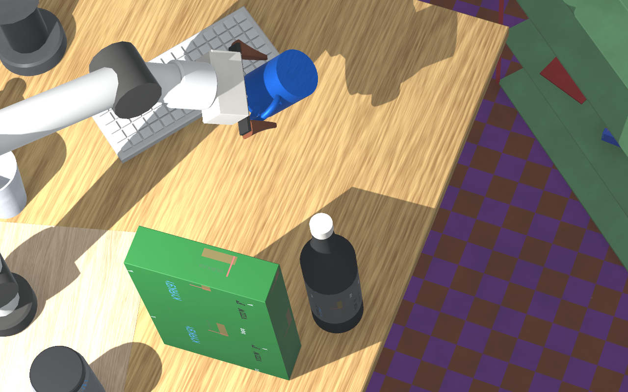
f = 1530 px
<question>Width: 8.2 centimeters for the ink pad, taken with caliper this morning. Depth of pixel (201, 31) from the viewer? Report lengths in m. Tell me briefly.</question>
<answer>Depth: 2.44 metres.</answer>
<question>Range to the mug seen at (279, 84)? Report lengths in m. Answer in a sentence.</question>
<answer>Its depth is about 2.13 metres.</answer>
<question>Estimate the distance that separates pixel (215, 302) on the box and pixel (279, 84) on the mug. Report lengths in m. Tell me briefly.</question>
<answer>About 0.34 metres, straight-line.</answer>
